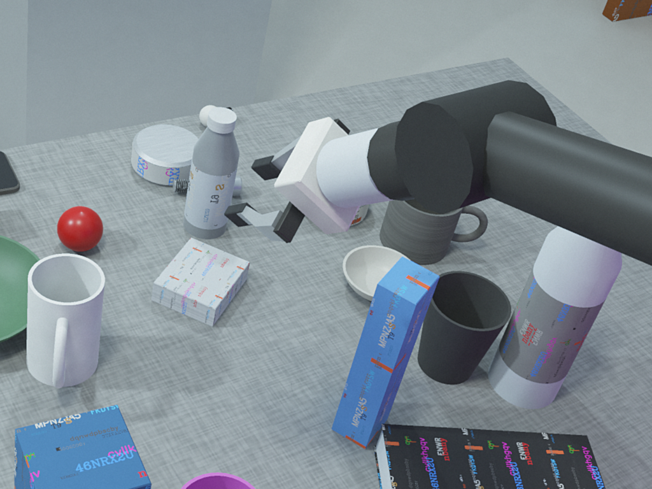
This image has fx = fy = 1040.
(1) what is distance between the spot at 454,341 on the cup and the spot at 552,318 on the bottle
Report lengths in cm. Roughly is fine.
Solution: 10 cm.
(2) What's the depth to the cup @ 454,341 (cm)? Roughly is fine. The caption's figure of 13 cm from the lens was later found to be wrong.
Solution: 104 cm.
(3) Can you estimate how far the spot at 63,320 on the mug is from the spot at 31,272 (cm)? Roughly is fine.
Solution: 6 cm.
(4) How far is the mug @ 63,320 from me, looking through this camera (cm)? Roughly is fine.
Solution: 92 cm.
